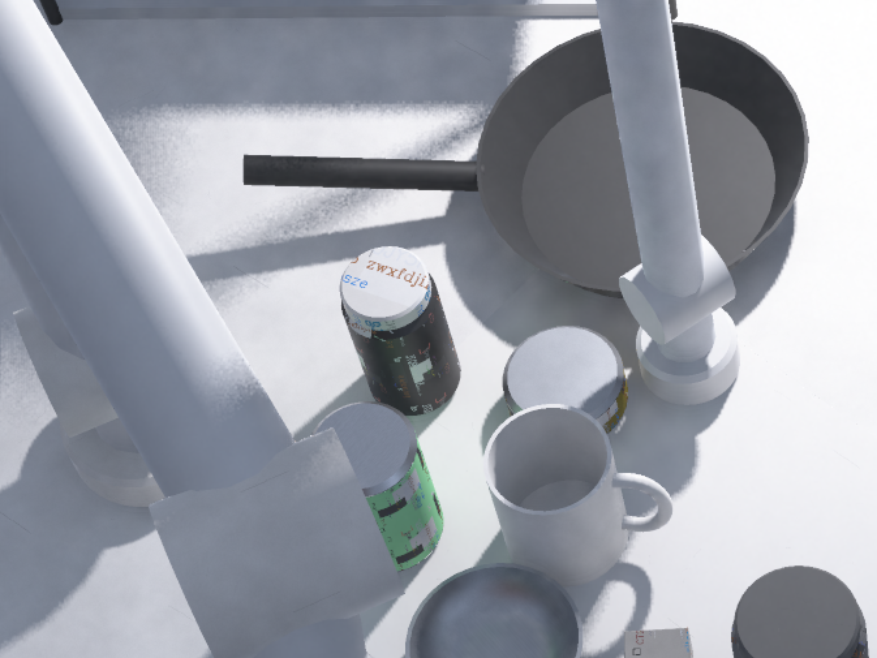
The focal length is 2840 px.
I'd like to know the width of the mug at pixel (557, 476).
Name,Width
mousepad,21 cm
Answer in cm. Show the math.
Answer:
Distance from the camera ≈ 189.7 cm
Endpoints: (495, 430), (619, 557)
Size in pixels = √((619 - 495)² + (557 - 430)²) = 177 px
True size = distance from the camera × size in pixels / focal length = 189.7 × 177 / 2840 = 11.8 cm
